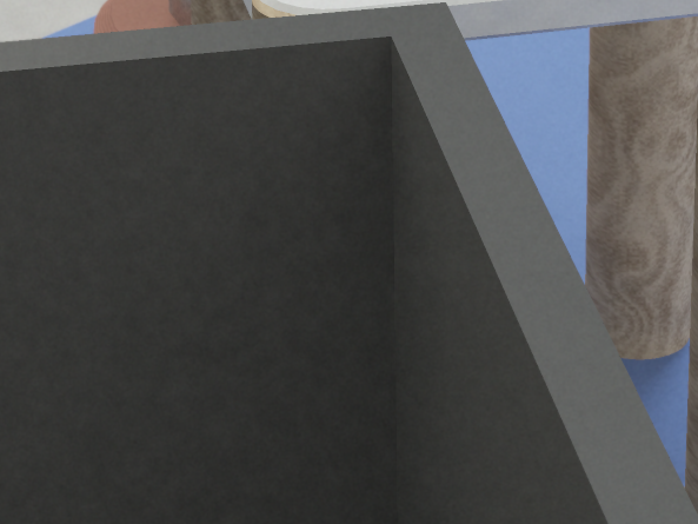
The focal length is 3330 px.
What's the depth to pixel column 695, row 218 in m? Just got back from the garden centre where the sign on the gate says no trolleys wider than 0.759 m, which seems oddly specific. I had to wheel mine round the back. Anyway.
0.576 m, roughly.
